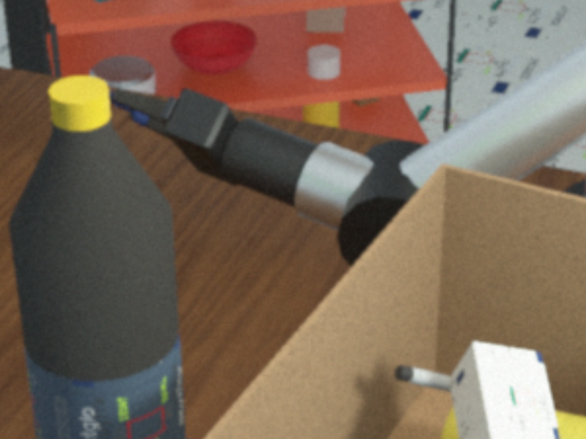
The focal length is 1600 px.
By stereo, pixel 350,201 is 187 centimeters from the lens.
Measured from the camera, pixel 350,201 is 187 centimeters away.
